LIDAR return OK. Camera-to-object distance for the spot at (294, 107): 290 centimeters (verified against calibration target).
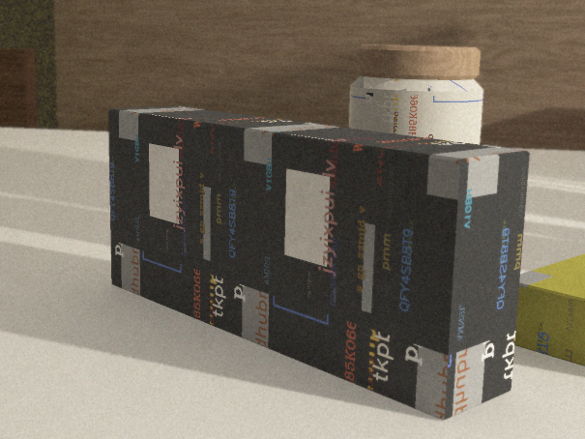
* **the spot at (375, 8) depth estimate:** 272.1 centimeters
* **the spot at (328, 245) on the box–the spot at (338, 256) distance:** 0.5 centimeters
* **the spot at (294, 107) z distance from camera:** 290 centimeters
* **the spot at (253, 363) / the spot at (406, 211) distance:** 7.8 centimeters
